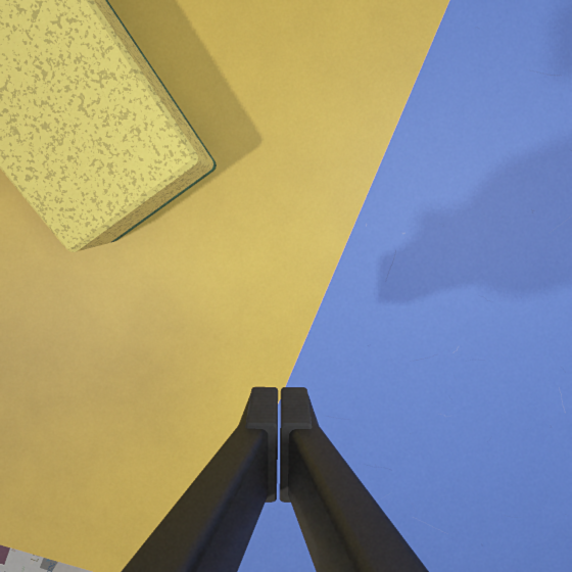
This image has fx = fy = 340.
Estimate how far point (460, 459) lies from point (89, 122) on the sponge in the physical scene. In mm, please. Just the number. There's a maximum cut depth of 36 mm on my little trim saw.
265
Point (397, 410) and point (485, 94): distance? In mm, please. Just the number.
173
